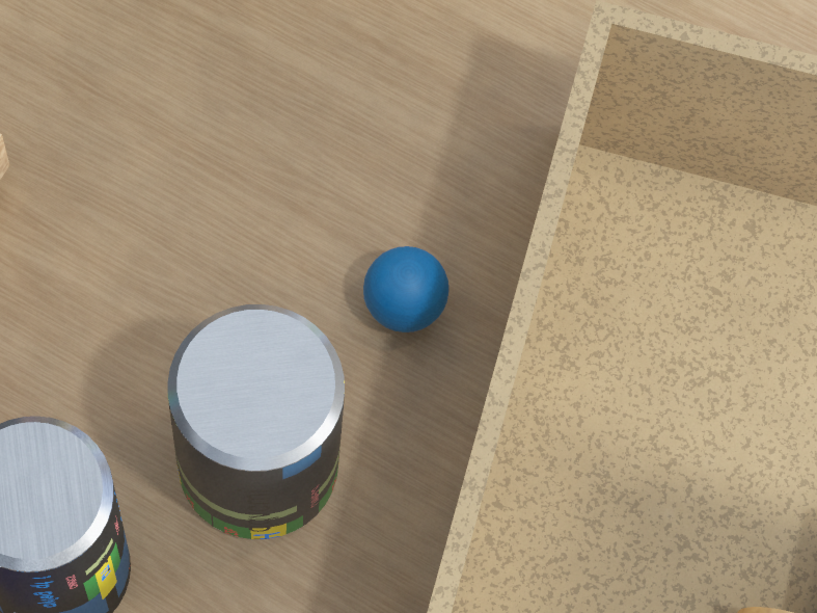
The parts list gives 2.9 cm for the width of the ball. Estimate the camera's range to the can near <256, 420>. about 68.9 cm
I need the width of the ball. 2.9 cm
